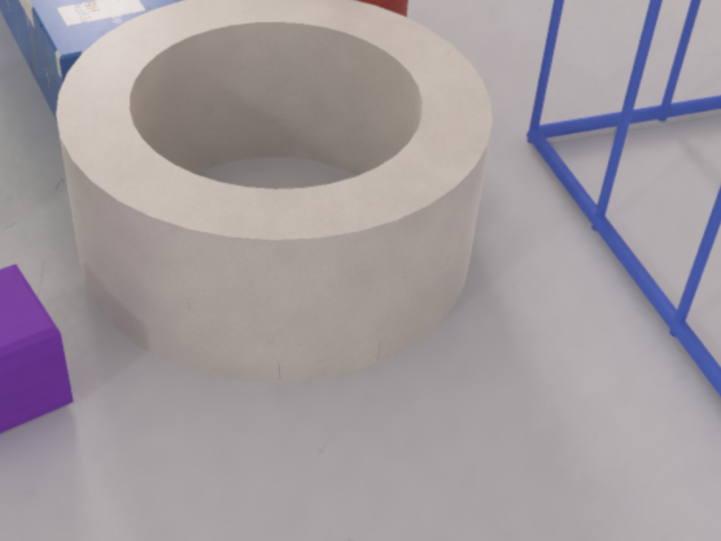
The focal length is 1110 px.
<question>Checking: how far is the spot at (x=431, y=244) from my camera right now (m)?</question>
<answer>0.271</answer>
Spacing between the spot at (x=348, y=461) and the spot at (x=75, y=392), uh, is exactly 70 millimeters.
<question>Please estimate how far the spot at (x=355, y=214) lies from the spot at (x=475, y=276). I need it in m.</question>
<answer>0.068</answer>
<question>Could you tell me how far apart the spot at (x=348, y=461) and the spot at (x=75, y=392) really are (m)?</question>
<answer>0.07</answer>
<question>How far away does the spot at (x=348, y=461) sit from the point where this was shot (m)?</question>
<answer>0.263</answer>
